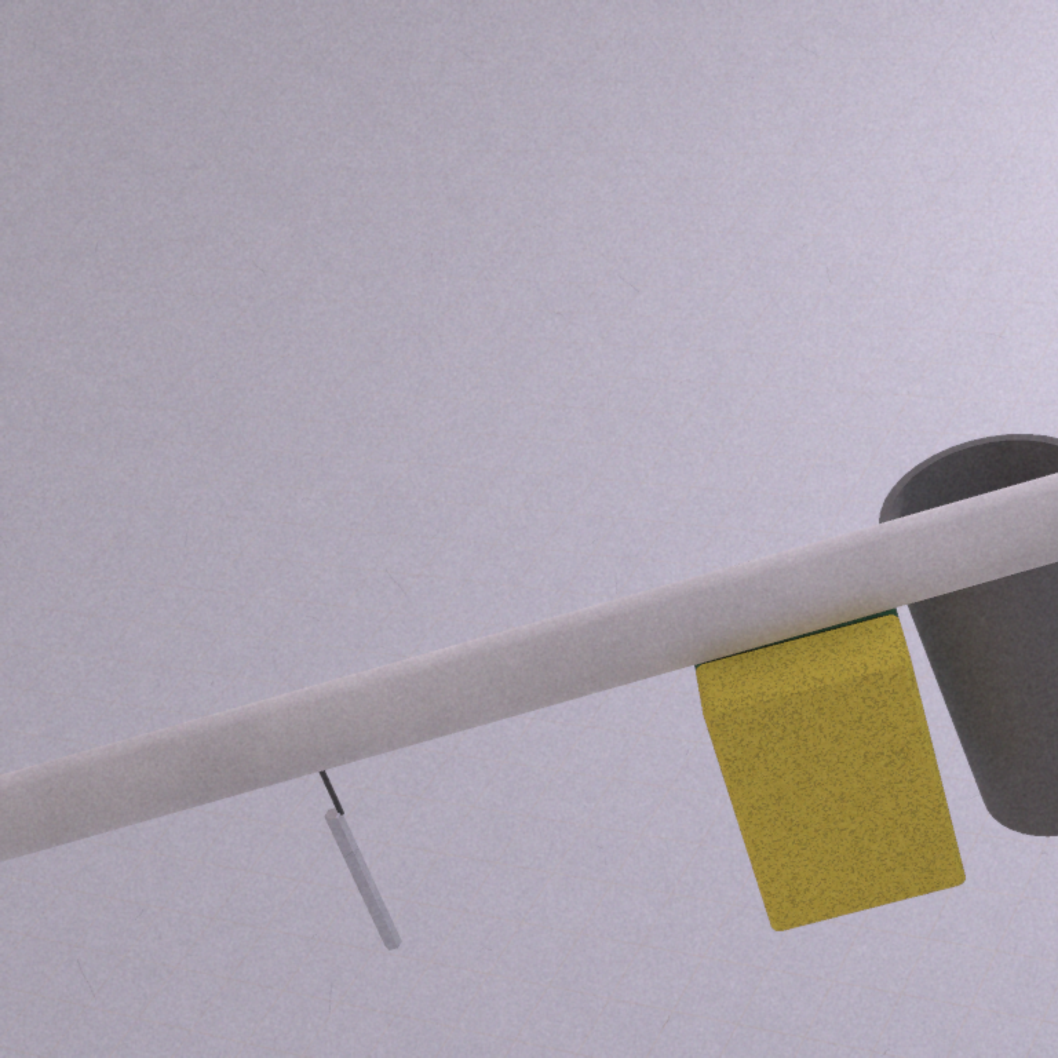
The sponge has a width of 6 centimeters.
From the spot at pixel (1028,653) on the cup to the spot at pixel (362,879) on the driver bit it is 20 centimeters.
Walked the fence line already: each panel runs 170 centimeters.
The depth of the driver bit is 71 centimeters.
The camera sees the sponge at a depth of 67 centimeters.
